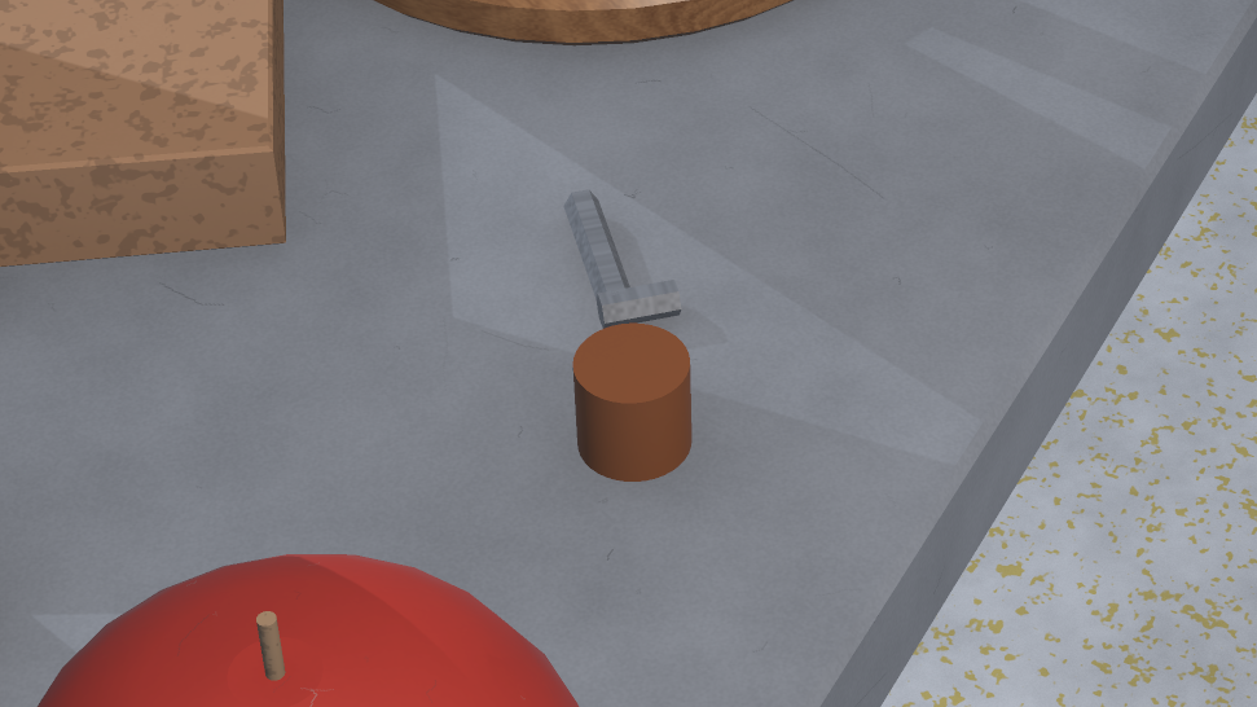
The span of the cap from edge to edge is 2cm.
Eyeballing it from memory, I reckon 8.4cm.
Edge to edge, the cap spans 2cm.
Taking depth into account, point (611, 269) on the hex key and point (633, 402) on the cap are 5.1cm apart.
